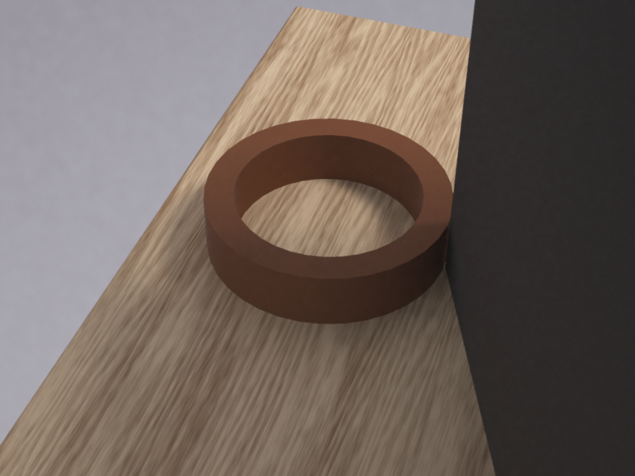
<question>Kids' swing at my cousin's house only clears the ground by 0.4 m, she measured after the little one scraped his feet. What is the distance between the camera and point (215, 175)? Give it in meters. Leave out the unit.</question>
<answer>0.468</answer>
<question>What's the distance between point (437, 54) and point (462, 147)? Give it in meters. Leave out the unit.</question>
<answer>0.174</answer>
